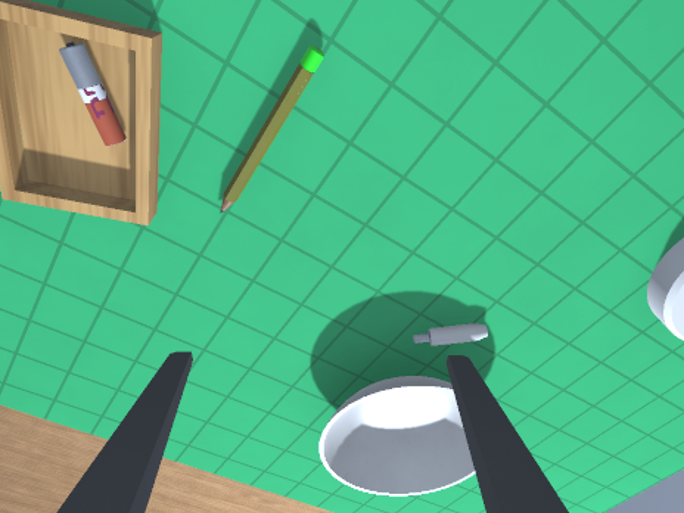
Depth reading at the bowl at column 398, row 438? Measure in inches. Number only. 14.5
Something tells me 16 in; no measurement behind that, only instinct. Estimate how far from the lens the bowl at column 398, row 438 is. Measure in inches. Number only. 14.5
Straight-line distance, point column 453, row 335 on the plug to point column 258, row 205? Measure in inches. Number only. 5.9
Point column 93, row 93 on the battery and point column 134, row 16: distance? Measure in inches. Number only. 1.5
